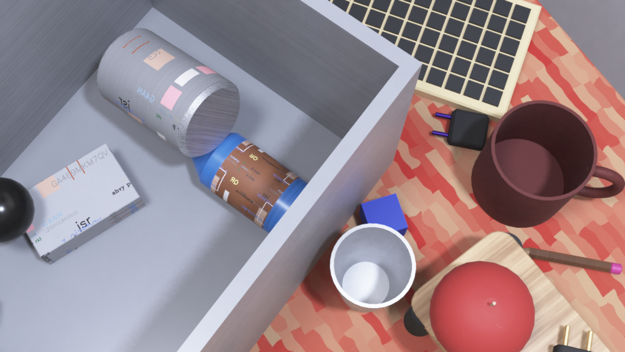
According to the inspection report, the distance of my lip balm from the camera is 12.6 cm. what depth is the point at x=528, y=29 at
85 cm
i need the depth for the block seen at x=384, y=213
77.3 cm
